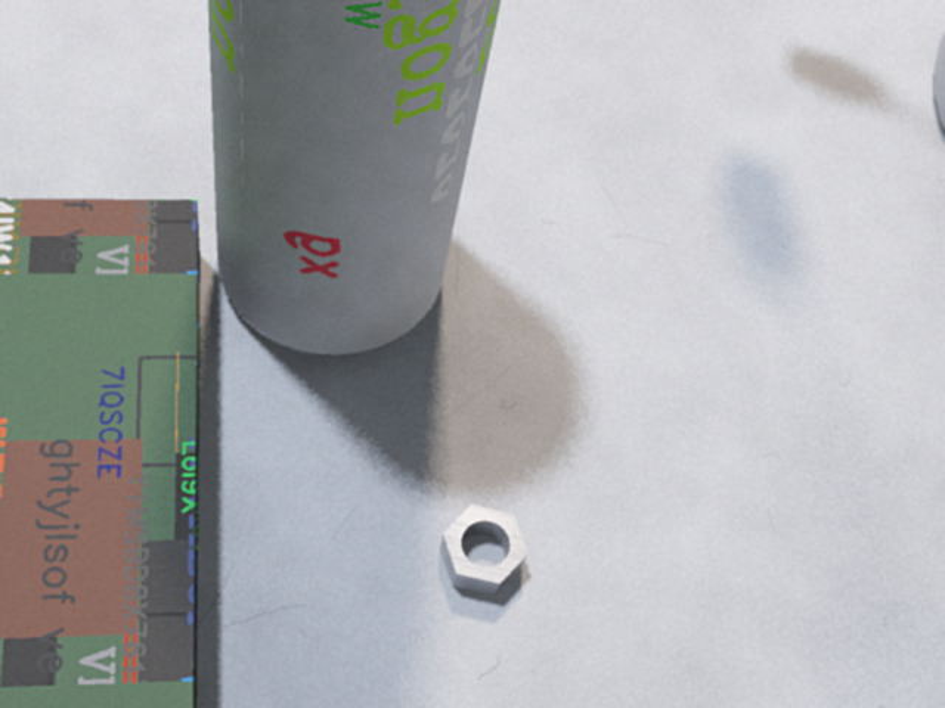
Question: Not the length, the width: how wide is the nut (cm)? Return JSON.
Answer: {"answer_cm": 1.8}

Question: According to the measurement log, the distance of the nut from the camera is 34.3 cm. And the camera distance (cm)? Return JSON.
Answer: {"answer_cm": 34.3}

